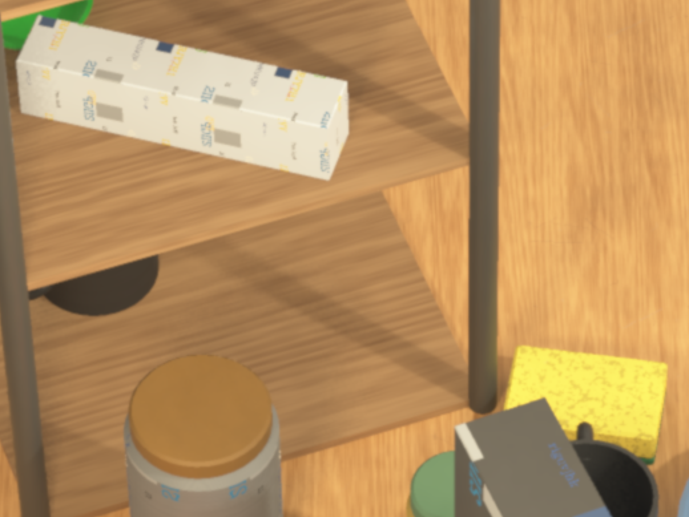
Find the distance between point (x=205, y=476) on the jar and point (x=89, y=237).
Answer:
0.15 metres.
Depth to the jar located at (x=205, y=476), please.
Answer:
2.86 metres.
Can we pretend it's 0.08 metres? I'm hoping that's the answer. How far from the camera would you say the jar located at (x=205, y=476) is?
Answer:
2.86 metres.
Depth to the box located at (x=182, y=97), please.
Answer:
2.86 metres.
